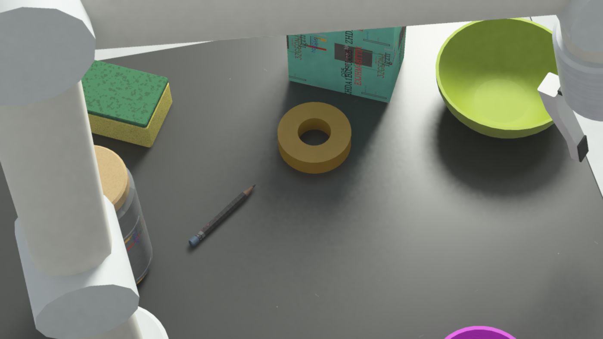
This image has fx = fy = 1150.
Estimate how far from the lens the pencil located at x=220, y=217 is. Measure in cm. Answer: 106.5
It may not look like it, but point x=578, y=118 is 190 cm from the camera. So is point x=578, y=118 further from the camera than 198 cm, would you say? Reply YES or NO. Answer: NO
